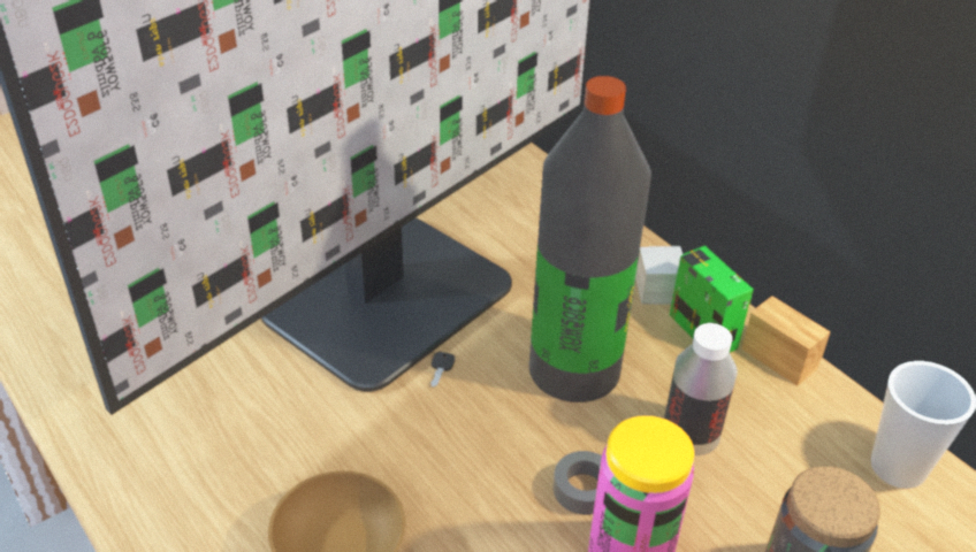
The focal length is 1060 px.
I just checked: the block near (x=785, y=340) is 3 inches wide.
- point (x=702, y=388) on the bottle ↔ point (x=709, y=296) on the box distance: 6 inches
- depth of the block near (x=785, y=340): 40 inches
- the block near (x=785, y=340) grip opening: 3 inches
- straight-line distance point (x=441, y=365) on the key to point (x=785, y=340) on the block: 13 inches
